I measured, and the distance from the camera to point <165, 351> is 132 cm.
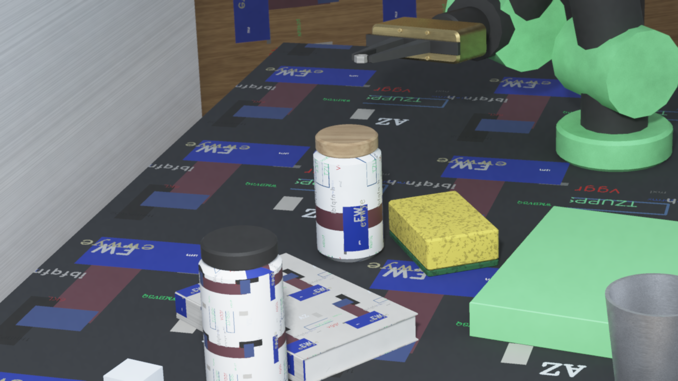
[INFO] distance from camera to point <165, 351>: 132 cm
